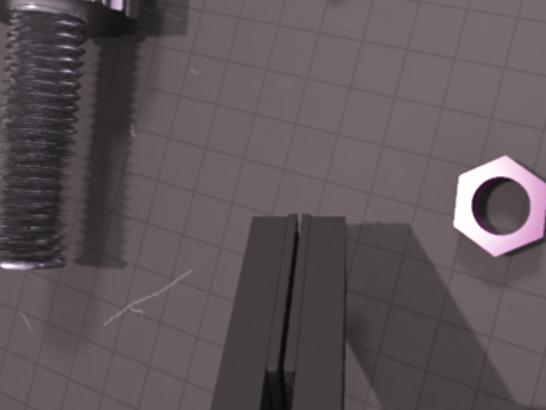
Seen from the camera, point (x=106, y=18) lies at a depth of 5.8 inches.
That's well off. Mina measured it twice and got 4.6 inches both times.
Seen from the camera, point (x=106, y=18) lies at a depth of 4.6 inches.
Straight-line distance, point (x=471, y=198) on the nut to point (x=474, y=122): 0.5 inches.
